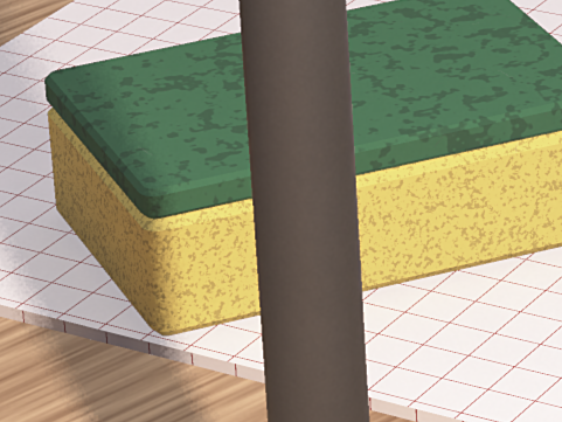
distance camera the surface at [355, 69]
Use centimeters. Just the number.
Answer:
76.6
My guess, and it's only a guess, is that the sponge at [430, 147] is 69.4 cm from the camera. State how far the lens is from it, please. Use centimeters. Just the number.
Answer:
74
